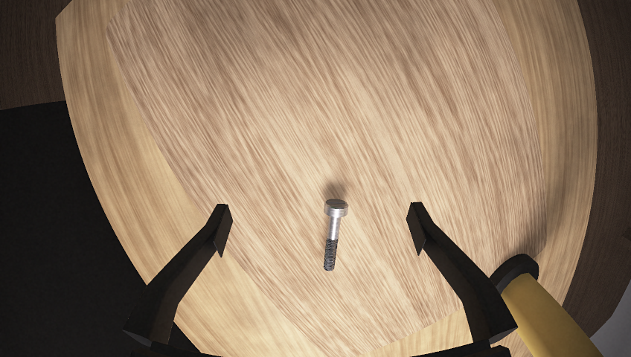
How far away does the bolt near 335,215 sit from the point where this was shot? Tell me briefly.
7.4 inches from the camera.

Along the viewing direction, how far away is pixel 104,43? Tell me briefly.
The camera is 6.2 inches from pixel 104,43.

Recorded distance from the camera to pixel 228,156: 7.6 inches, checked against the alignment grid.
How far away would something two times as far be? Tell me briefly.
It works out to 15.2 inches.

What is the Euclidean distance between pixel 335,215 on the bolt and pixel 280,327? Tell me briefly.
I get 6.5 inches.

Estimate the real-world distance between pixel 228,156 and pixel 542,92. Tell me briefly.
I get 12.2 inches.

